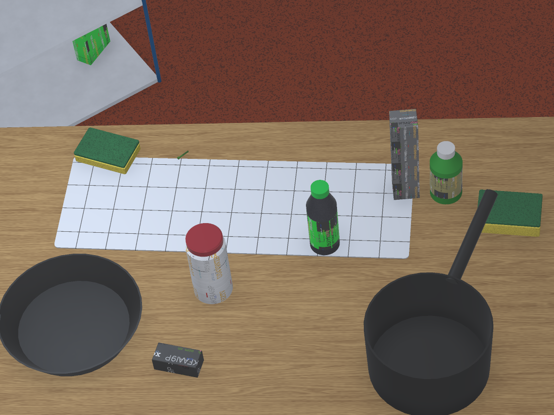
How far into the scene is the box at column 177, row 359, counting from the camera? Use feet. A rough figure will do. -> Somewhere near 9 feet.
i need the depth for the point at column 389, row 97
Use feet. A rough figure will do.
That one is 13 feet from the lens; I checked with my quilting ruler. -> No need to estimate: it's 13 feet.
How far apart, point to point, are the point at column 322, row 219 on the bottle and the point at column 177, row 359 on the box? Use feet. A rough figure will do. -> I get 1 foot.
